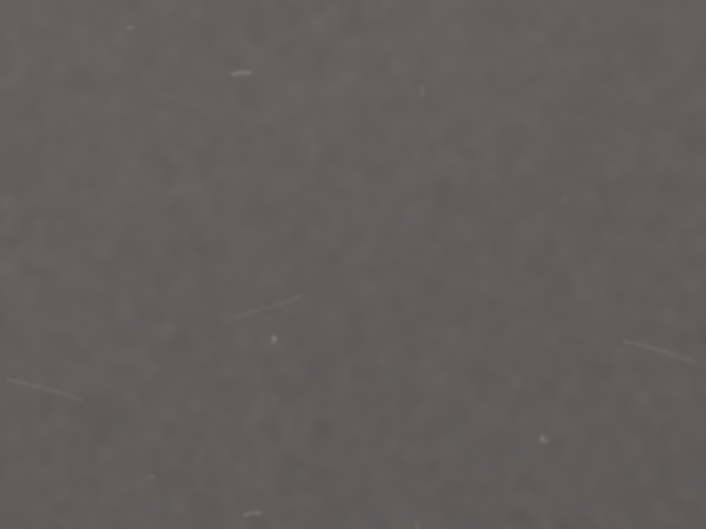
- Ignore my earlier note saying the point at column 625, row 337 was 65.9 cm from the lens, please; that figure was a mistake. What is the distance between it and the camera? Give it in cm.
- 84.6cm
